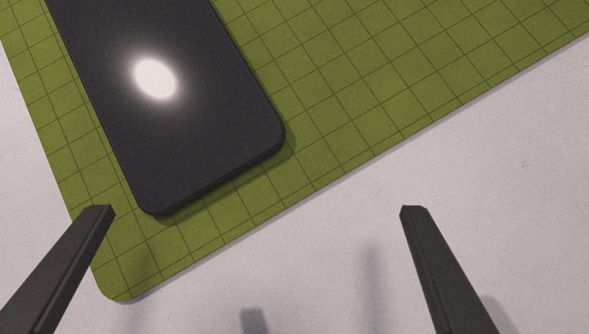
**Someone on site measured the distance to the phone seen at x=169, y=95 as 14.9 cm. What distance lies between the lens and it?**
14.9 cm

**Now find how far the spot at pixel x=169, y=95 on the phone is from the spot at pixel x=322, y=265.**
10.3 cm

